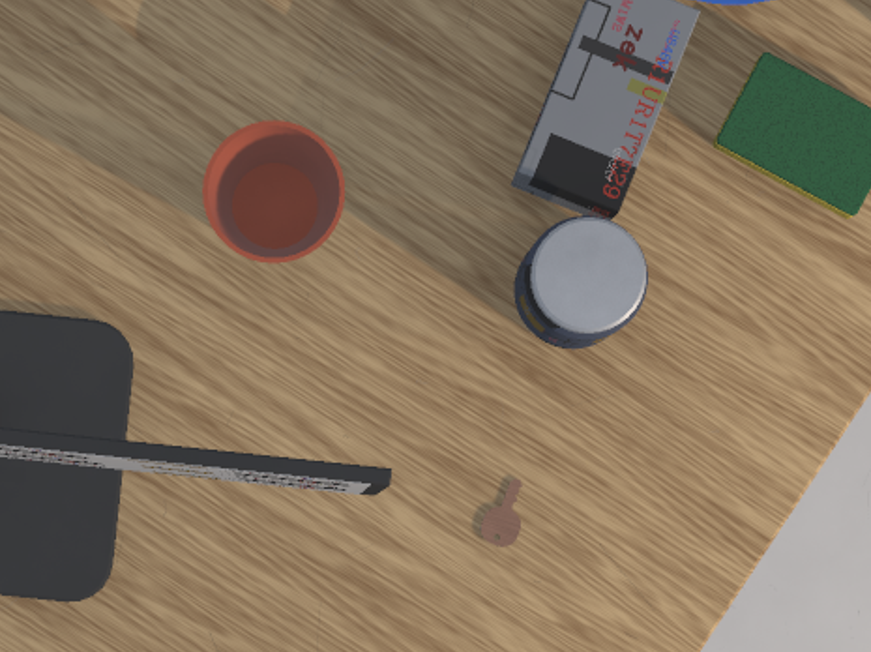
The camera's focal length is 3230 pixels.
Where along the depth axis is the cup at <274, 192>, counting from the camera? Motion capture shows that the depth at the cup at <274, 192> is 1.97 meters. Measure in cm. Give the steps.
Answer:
Depth ≈ 197.0 cm (as stated)
So the depth is 197.0 cm.
